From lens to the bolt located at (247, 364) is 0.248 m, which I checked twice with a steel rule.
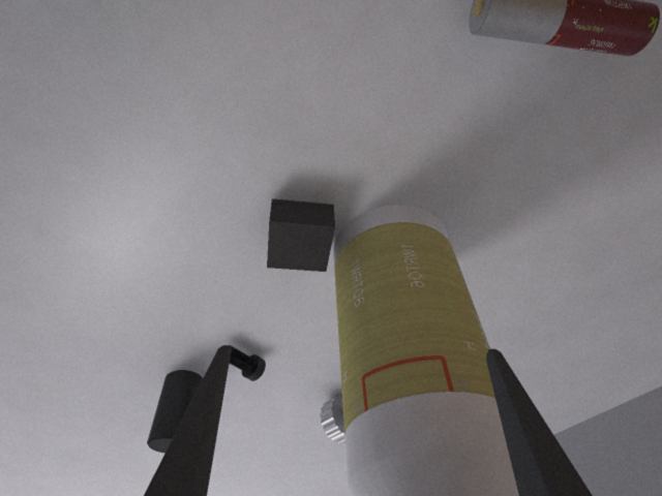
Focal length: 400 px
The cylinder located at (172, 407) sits 0.249 m from the camera.
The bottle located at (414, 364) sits 0.123 m from the camera.
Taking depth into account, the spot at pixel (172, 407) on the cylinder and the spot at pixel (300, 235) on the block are 0.156 m apart.
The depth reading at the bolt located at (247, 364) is 0.248 m.
